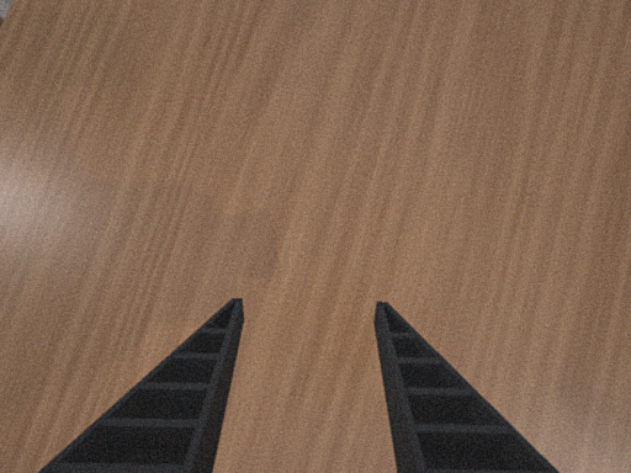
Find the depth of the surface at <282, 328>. Approximately 0.18 metres
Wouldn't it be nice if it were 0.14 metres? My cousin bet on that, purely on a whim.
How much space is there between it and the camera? Approximately 0.18 metres
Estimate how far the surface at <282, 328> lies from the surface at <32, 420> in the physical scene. Approximately 0.14 metres
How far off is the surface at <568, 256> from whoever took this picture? Approximately 0.17 metres
